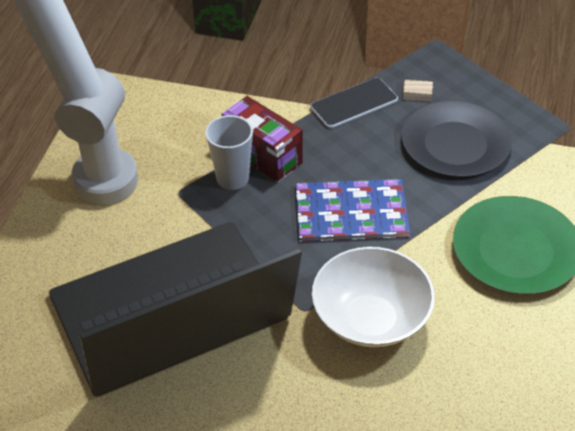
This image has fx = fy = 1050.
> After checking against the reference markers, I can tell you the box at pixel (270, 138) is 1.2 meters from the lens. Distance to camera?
1.2 meters.
